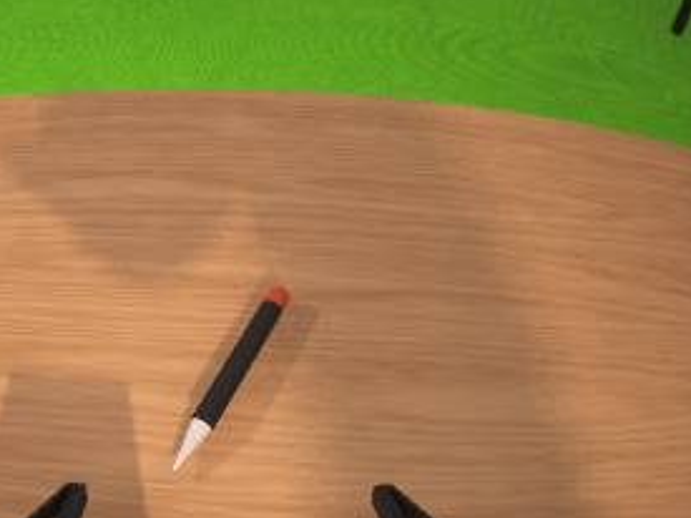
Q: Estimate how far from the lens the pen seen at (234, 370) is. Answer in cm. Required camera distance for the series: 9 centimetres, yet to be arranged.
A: 25
